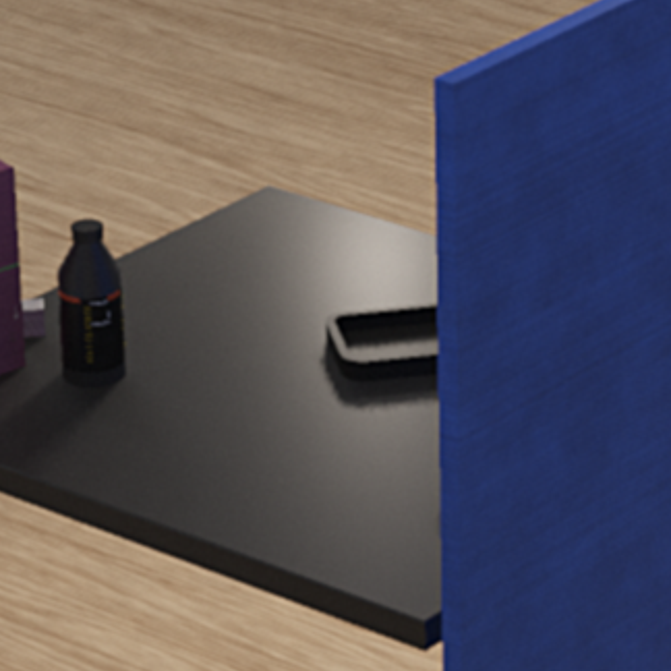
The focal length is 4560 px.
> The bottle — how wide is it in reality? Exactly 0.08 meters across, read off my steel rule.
0.08 meters
